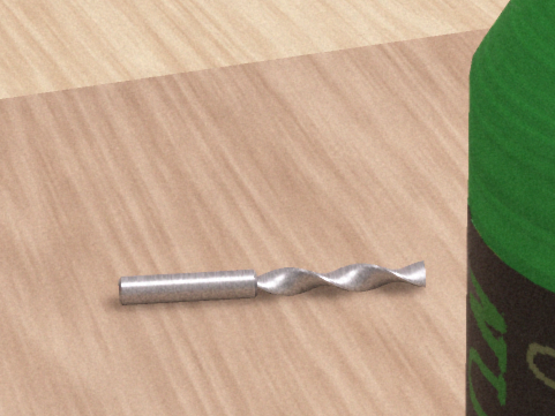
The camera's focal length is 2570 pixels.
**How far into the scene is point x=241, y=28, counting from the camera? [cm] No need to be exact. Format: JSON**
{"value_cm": 67}

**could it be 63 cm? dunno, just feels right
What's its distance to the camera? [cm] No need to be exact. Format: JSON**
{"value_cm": 67}

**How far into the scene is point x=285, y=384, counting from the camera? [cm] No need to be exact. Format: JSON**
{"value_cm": 51}

